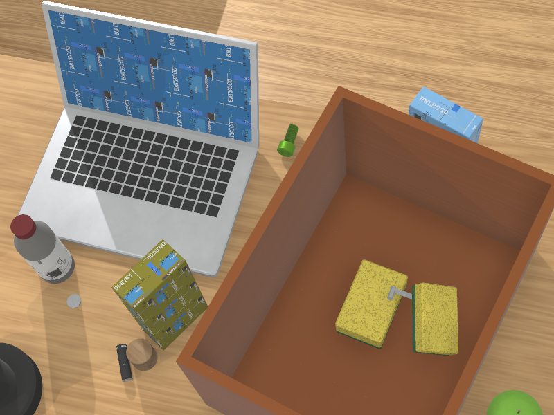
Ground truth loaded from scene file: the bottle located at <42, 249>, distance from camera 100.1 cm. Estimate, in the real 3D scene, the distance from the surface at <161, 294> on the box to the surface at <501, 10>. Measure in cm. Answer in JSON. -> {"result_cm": 116.5}
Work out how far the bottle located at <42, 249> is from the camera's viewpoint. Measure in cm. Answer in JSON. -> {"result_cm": 100.1}
